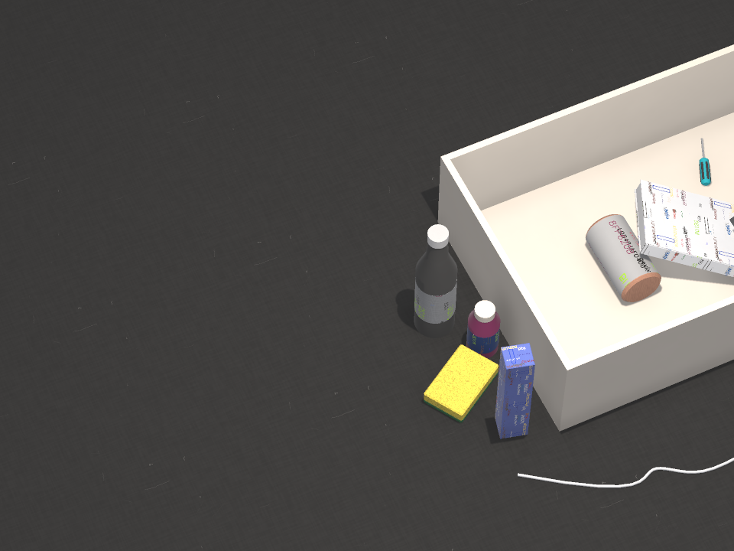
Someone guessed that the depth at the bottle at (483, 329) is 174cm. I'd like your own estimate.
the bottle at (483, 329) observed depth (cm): 376
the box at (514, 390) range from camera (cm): 364
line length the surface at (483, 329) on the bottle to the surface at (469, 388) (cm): 9
